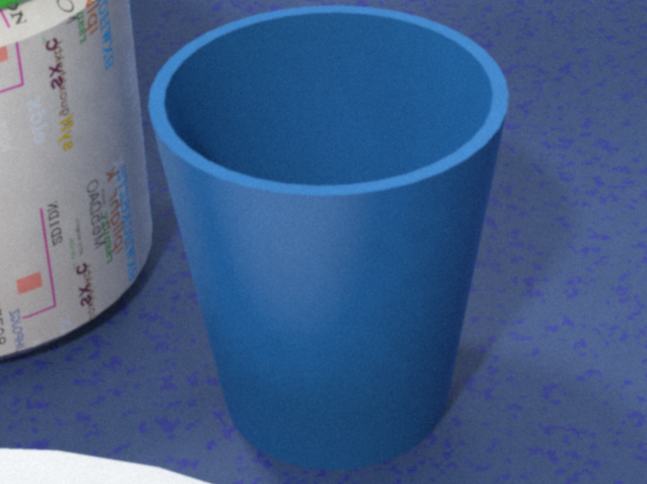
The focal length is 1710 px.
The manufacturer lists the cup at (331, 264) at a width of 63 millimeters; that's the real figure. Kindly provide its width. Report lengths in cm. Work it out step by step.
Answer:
Actual size ~ 6.3 cm (as stated)
There's nothing to calculate: the width is 6.3 cm.
